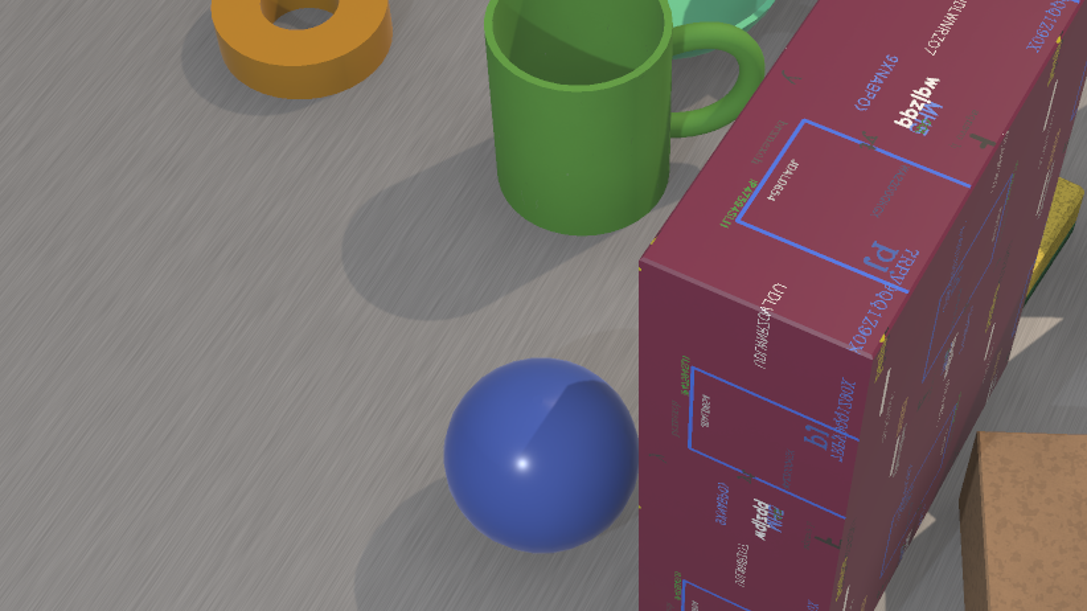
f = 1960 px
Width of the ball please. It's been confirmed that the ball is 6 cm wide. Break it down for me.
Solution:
Physical size = 6.0 cm (given)
No estimate is needed, so the answer is 6.0 cm.
